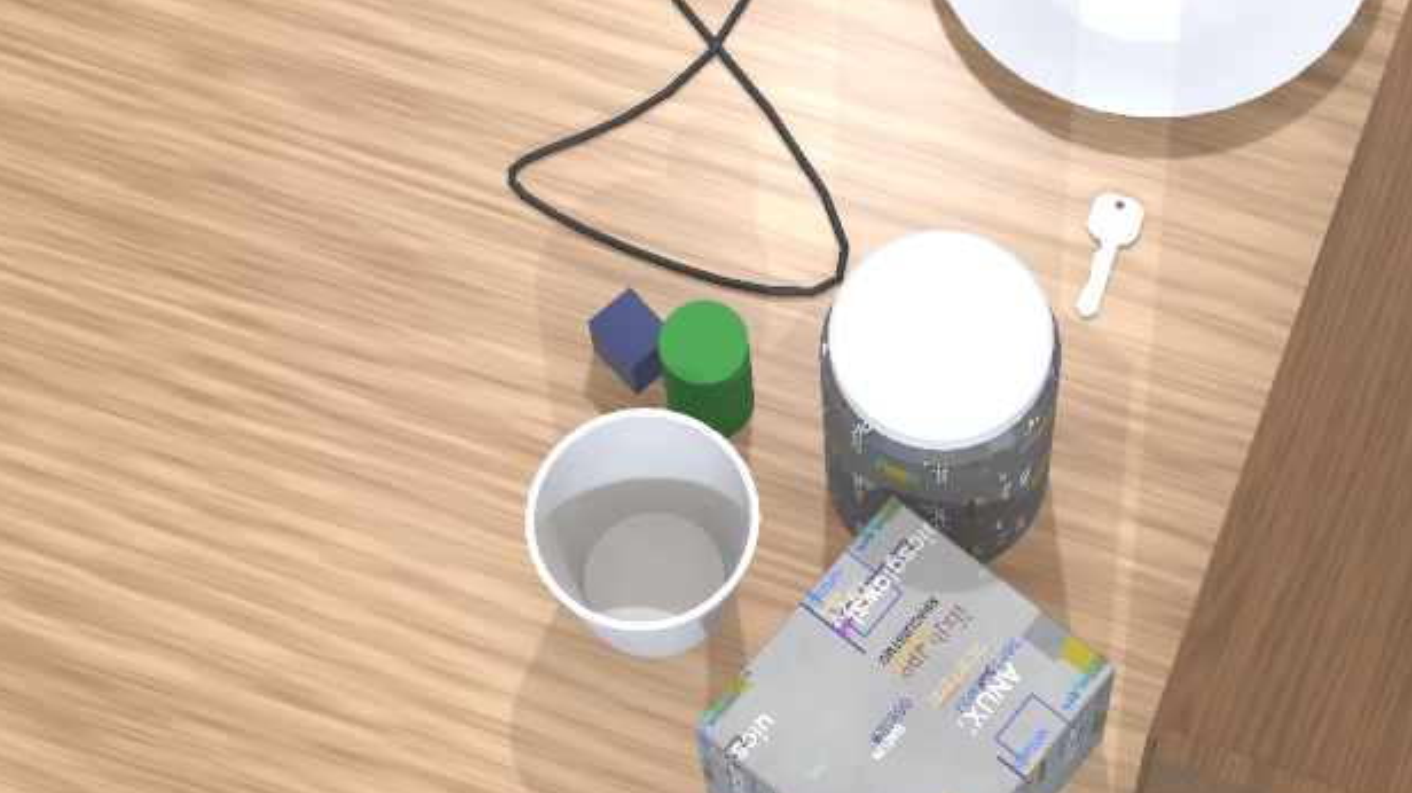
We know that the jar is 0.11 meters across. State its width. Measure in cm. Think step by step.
Actual size = 11.0 cm (given)
No estimate is needed, so the answer is 11.0 cm.
